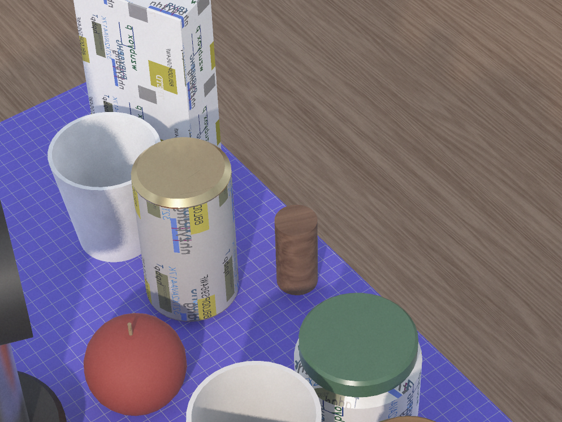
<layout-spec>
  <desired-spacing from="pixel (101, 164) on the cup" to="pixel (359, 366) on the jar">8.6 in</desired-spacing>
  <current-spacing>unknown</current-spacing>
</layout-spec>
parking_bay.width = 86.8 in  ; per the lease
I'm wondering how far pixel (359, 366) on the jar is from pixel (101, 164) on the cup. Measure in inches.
11.8 in

